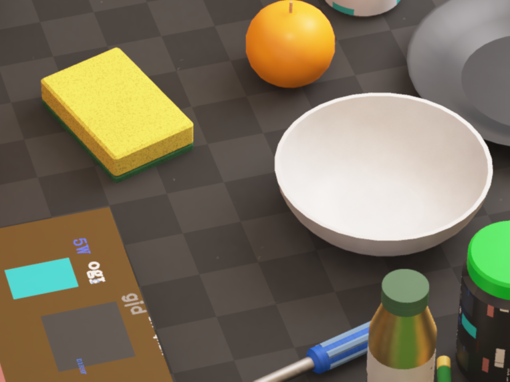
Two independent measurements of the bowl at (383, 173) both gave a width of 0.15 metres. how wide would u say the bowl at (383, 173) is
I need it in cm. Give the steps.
True size ~ 15.0 cm, as given
So the width is 15.0 cm.
